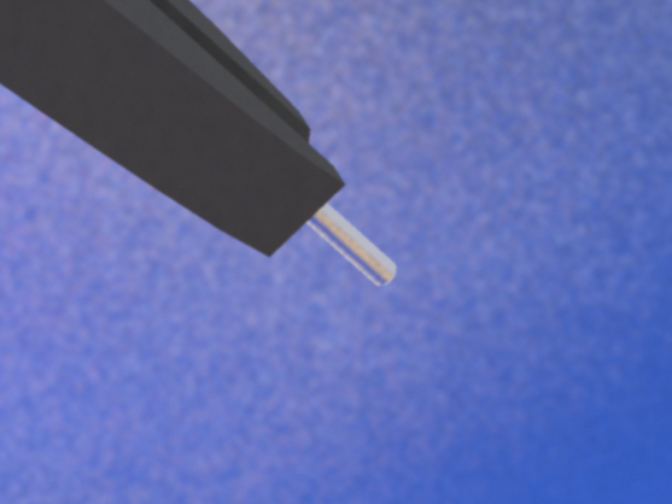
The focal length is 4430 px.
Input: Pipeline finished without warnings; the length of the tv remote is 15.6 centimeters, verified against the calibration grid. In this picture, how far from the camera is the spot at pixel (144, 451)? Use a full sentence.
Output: The z-distance from the camera to the spot at pixel (144, 451) is 80.9 centimeters.
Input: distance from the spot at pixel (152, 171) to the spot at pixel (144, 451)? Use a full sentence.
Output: A string stretched from the spot at pixel (152, 171) to the spot at pixel (144, 451) would measure 23.1 centimeters.
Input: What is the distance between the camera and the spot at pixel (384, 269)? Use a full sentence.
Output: The distance from the camera to the spot at pixel (384, 269) is 62.5 centimeters.
